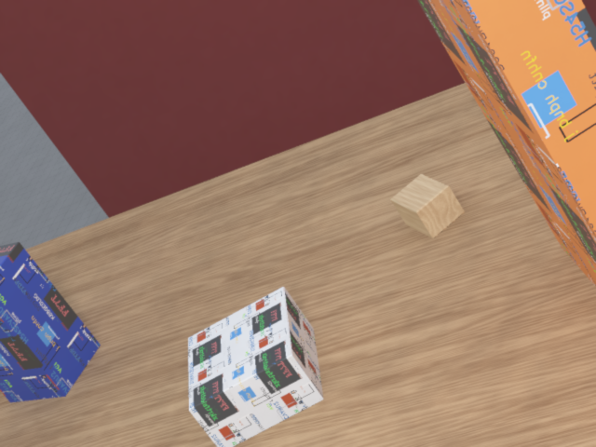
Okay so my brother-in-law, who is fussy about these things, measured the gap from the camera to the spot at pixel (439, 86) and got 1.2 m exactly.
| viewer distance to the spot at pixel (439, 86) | 1.2 m |
